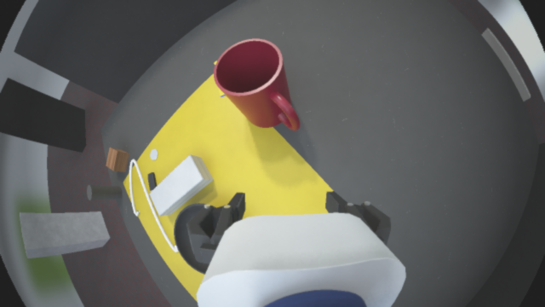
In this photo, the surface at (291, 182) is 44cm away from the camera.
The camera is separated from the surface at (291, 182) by 44cm.
